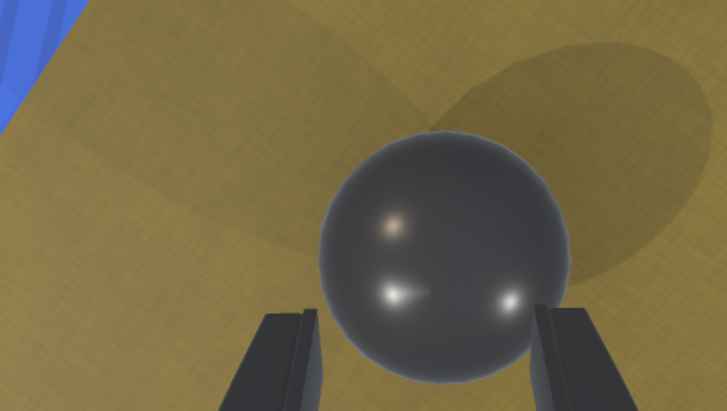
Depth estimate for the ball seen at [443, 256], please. ~15.9cm
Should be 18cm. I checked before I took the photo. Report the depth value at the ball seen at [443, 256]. 18cm
